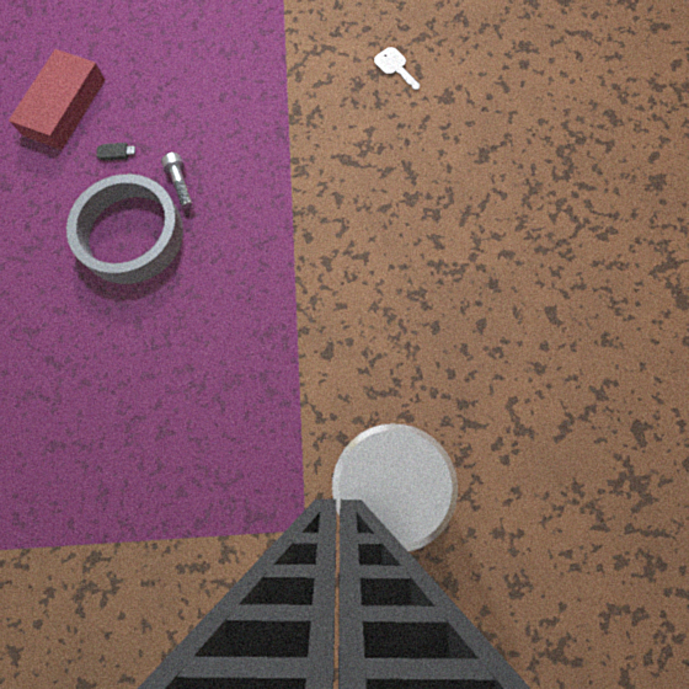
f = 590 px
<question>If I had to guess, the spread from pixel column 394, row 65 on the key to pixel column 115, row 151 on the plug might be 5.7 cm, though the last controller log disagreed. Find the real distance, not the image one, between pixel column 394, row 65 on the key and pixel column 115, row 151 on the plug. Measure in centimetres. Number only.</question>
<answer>27.1</answer>
